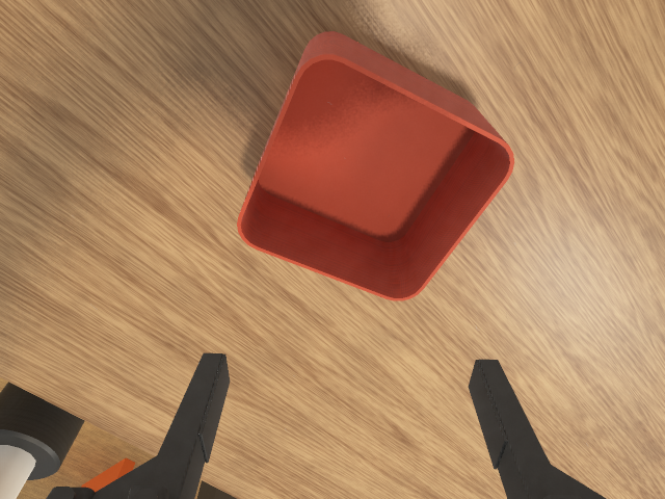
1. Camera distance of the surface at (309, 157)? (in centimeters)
26.9
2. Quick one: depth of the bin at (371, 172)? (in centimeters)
27.4
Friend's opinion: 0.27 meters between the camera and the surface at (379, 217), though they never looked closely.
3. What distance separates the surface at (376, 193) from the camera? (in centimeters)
28.3
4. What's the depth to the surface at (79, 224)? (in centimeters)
30.2
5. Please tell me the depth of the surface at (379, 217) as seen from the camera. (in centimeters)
29.3
